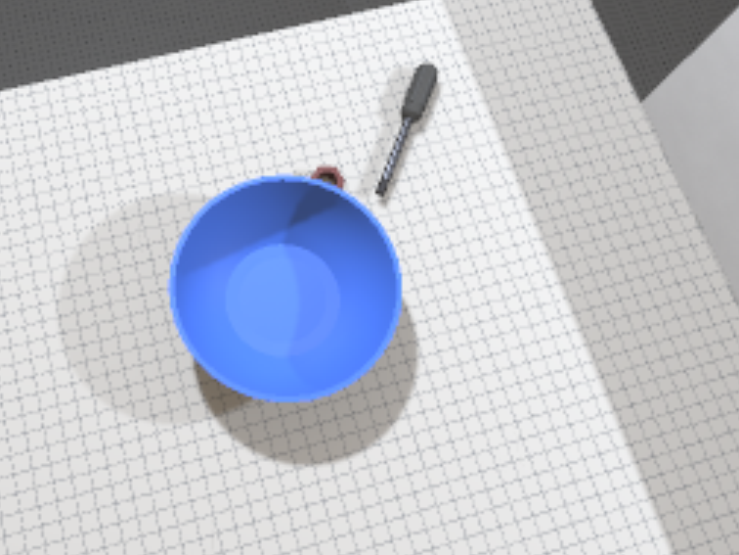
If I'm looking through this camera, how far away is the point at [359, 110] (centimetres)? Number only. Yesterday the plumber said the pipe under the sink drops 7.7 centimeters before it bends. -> 49.4
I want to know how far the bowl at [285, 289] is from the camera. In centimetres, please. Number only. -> 45.1
